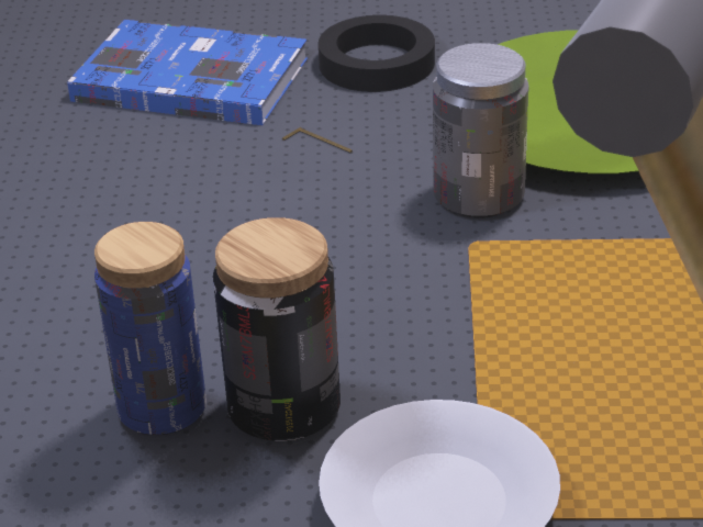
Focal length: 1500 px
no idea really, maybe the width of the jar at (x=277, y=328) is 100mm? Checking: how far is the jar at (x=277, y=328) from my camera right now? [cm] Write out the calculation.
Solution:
True size ≈ 7.5 cm
Opposite edges: (218, 333), (335, 325)
Size in pixels = √((335 − 218)² + (333 − 325)²) = 117 px
Depth = focal length × true size / size in pixels = 1500 × 7.5 / 117 = 96.2 cm
